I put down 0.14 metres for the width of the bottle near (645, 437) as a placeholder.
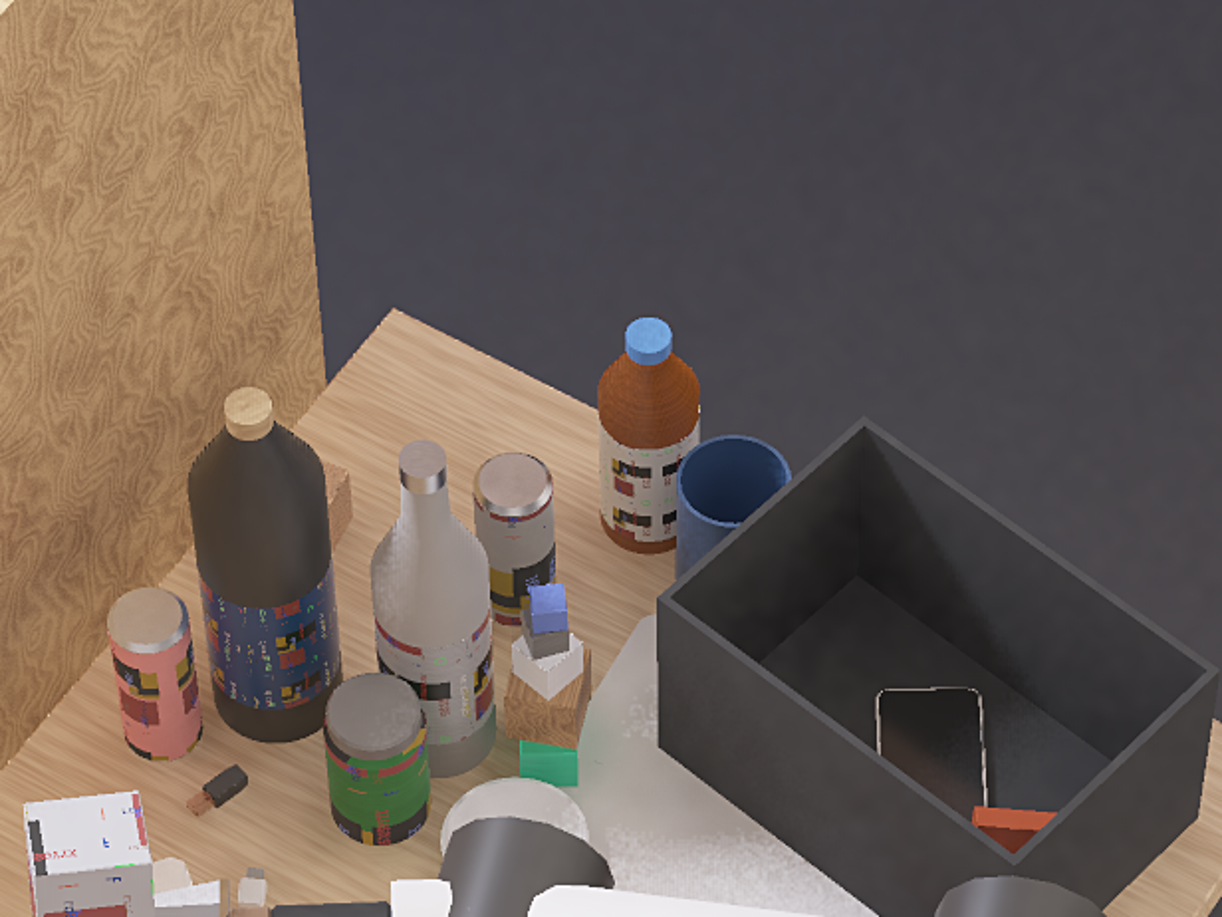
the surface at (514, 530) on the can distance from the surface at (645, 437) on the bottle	0.11 metres.
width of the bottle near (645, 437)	0.07 metres.
